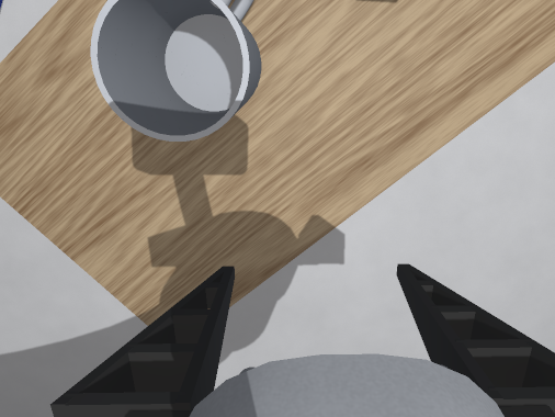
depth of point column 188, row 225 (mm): 333
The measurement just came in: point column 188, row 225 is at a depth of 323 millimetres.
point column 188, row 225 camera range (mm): 323
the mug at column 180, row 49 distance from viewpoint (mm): 274
